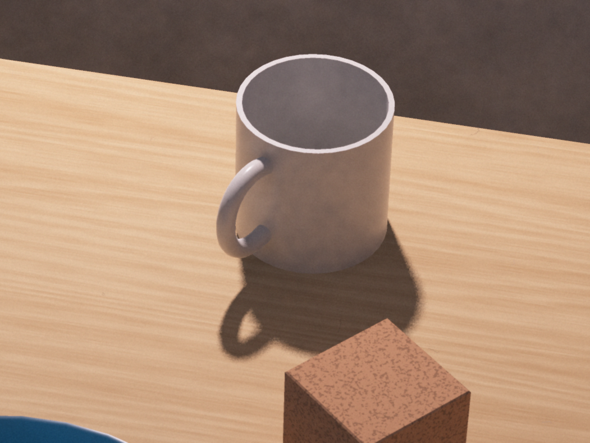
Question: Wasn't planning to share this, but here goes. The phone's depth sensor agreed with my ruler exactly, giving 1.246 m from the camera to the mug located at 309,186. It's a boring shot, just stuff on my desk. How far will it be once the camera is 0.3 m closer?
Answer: 0.946 m

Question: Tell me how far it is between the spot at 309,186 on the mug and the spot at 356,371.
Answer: 0.15 m

